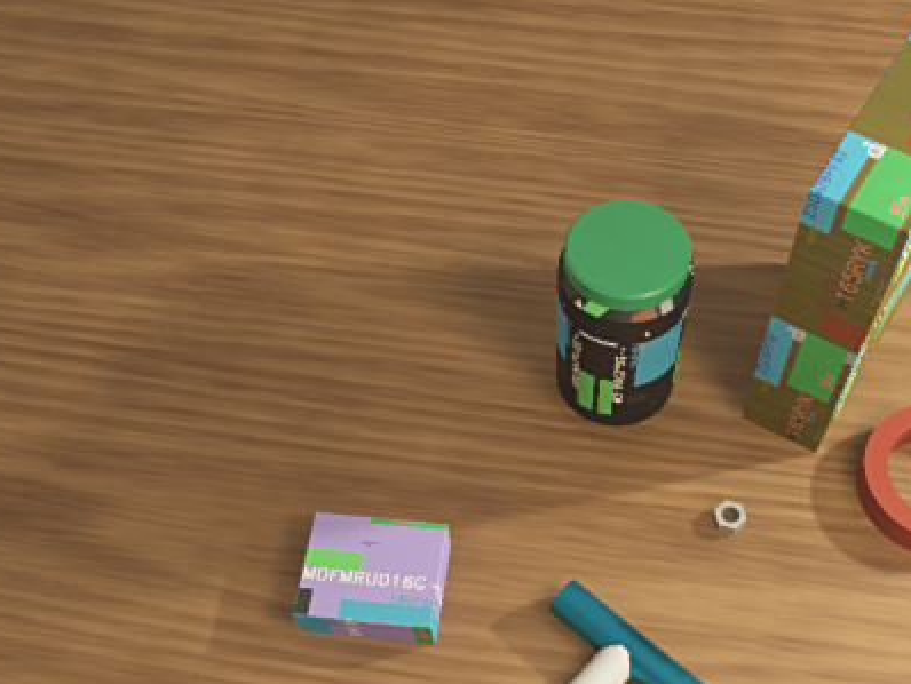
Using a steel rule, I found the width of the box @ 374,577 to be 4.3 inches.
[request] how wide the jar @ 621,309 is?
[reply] About 3.8 inches.
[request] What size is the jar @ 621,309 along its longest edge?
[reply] About 7.4 inches.
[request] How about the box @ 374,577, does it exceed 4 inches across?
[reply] Yes.
